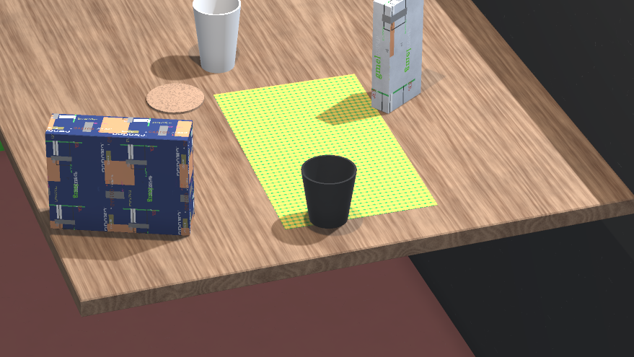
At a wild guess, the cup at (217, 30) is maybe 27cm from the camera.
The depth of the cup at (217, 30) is 420cm.
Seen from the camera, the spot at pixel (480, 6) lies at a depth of 477cm.
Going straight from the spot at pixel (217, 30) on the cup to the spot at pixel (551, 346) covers 95cm.
